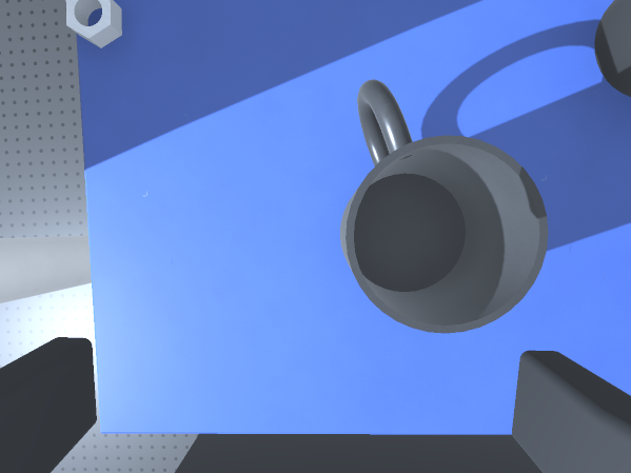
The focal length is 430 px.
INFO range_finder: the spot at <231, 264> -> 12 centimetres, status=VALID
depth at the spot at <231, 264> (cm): 12
